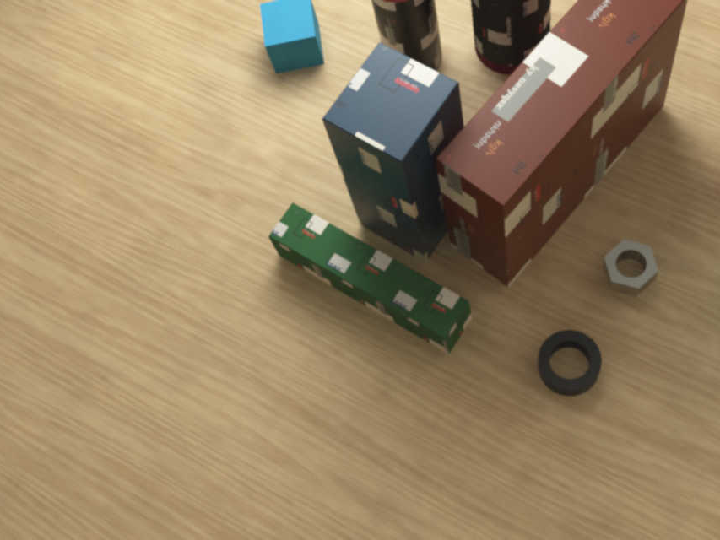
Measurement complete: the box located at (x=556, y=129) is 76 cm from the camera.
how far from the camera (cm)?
76 cm.
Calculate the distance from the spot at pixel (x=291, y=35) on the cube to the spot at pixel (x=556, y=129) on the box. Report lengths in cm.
30.4 cm.
